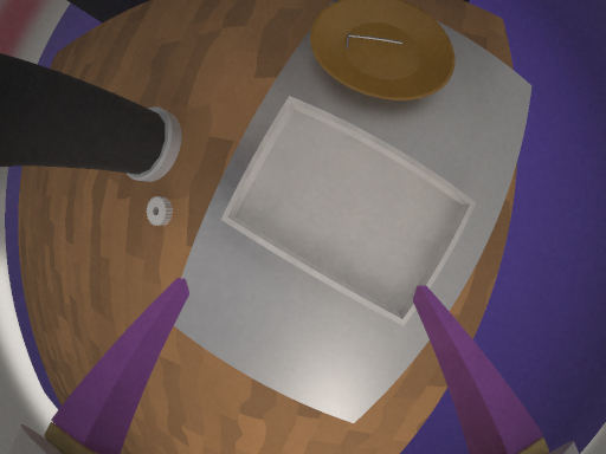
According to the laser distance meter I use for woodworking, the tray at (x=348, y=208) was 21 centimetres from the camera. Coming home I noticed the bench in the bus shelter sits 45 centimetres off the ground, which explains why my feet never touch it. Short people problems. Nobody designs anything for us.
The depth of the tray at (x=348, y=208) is 21 centimetres.
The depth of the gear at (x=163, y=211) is 23 centimetres.
